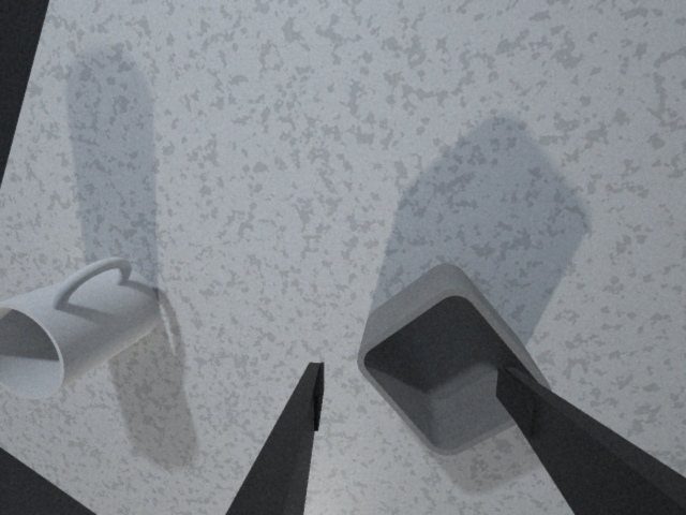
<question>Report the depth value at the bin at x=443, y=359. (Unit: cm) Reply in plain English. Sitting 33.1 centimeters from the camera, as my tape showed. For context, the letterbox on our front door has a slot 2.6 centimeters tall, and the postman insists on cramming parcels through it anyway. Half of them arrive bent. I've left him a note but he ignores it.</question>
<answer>You said it's 33.1 centimeters.</answer>
